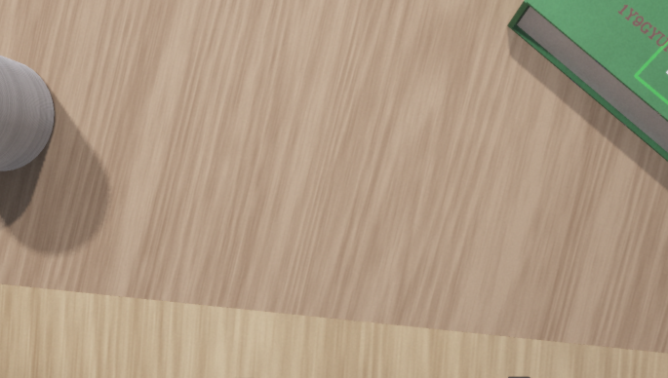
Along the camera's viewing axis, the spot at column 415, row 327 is 18 cm out.
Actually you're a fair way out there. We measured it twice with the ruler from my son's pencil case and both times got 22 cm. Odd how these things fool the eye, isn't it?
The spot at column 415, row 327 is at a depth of 22 cm.
